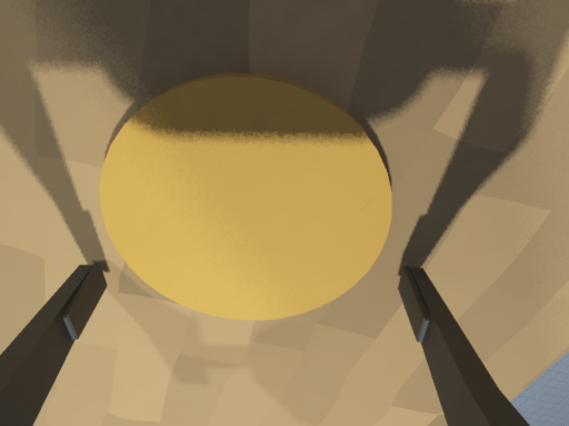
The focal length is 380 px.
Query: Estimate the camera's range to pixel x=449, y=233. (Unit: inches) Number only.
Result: 5.1
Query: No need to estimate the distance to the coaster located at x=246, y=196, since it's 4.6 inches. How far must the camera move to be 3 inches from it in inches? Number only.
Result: 1.6
